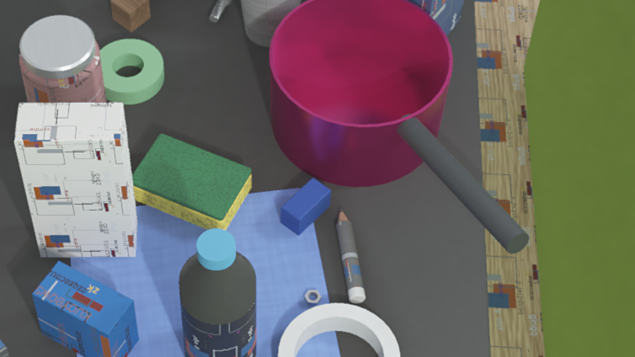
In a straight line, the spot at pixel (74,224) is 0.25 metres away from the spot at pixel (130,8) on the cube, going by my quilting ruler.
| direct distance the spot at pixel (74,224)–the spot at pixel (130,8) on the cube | 0.25 metres |
